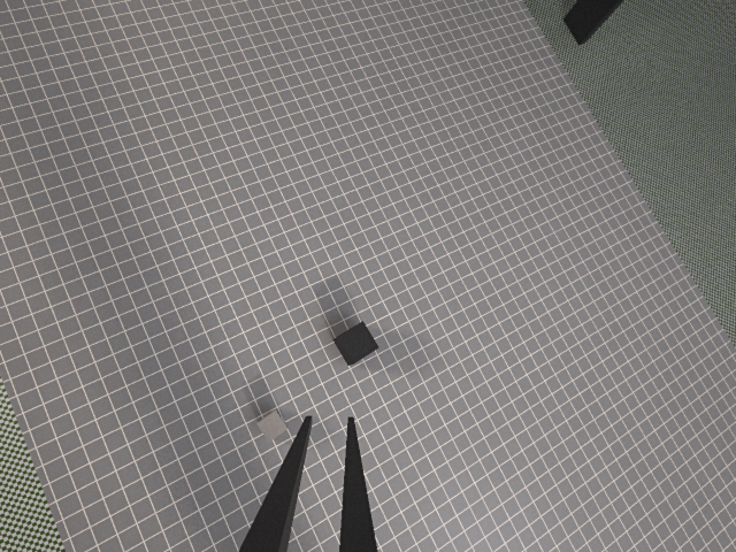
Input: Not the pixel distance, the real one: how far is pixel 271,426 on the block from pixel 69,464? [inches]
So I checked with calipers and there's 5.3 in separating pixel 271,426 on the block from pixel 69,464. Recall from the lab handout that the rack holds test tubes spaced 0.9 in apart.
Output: It's 5.3 in, as stated.
